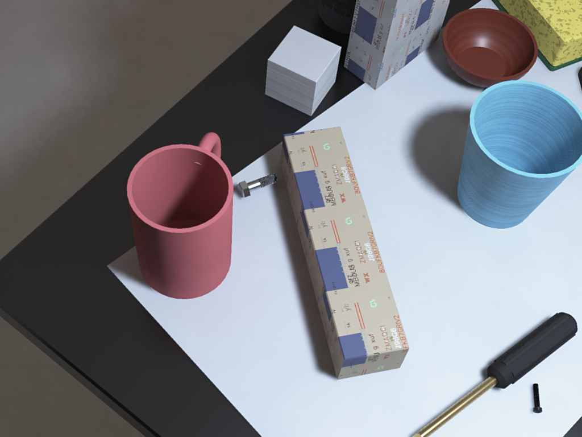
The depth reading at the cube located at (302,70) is 26.9 inches.
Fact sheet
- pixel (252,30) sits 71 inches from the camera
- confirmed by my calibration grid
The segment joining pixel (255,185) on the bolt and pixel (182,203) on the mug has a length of 2.5 inches.
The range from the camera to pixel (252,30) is 71 inches.
